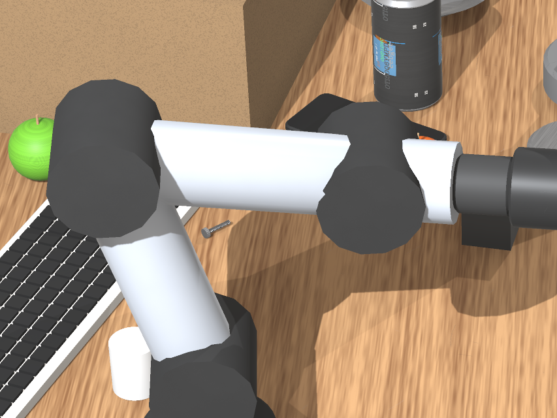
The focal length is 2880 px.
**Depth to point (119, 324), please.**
I'd estimate 2.5 m.

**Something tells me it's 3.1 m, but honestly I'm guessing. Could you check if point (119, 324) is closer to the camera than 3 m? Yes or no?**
yes

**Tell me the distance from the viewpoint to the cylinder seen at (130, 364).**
About 2.4 m.

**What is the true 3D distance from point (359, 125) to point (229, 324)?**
About 0.2 m apart.

